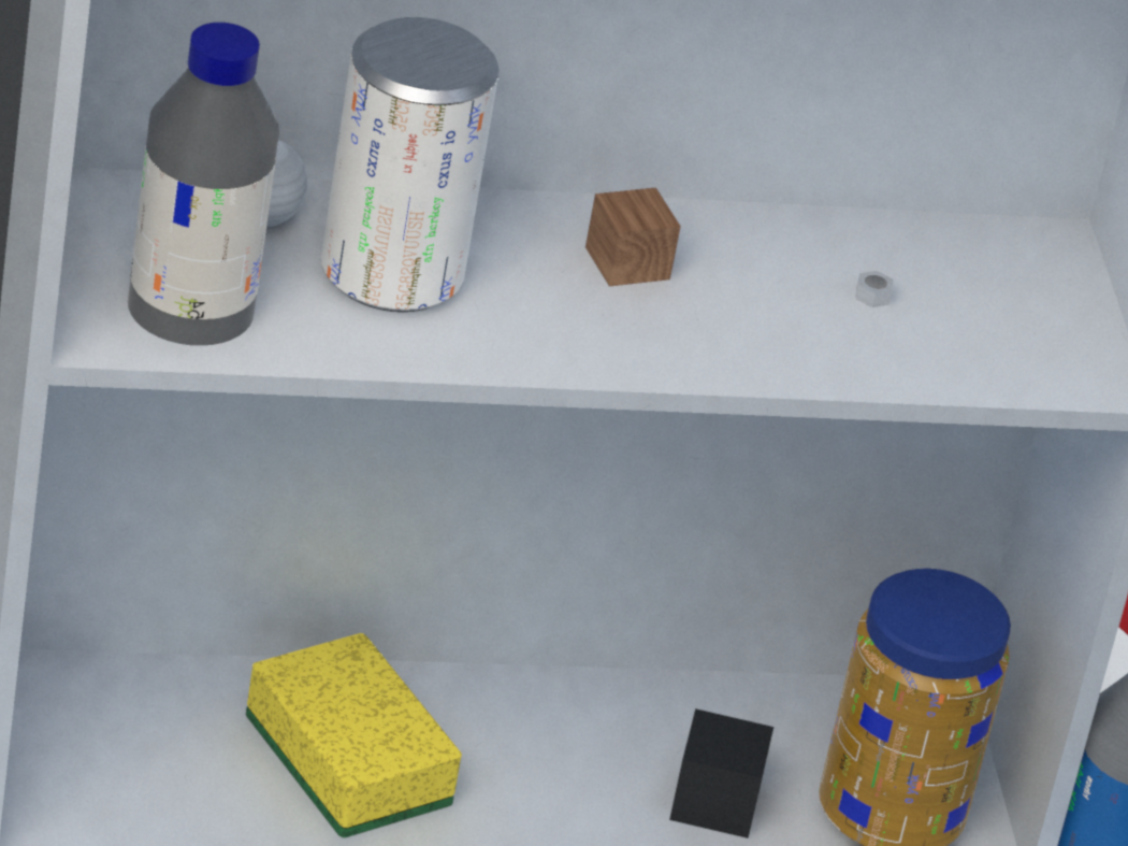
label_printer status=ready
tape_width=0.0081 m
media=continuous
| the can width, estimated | 0.07 m |
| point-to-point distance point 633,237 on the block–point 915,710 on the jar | 0.29 m |
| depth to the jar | 2.44 m |
